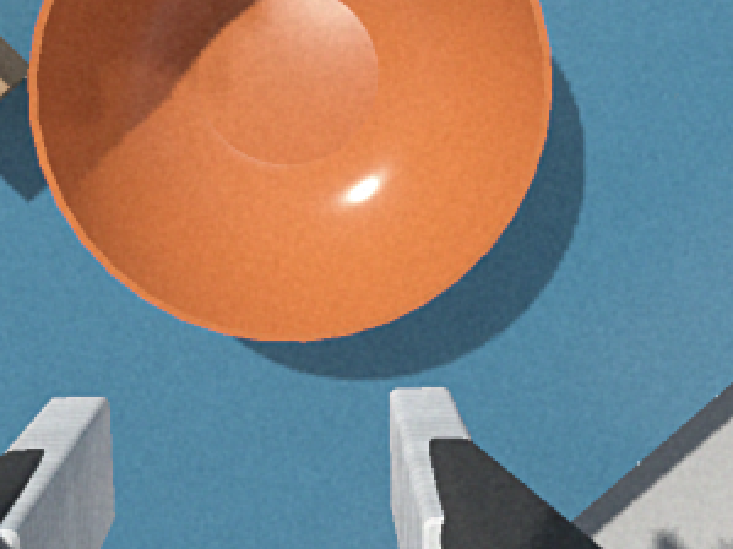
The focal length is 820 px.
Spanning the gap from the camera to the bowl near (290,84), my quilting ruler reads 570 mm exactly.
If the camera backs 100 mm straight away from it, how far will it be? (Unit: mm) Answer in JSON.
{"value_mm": 670}
